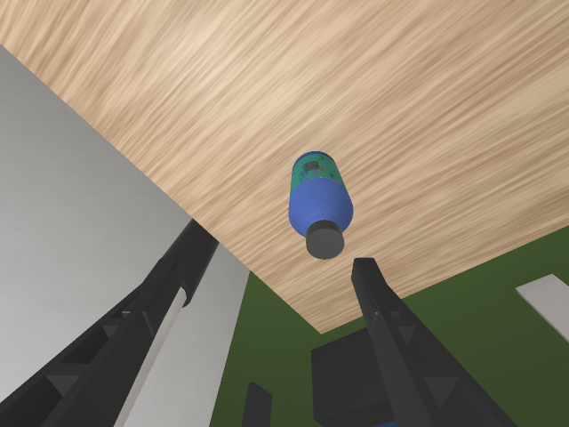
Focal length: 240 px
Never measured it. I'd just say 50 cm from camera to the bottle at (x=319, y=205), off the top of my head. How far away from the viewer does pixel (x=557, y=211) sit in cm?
34

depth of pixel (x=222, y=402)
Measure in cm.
200

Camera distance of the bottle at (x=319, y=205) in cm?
21

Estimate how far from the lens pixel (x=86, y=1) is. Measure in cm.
26

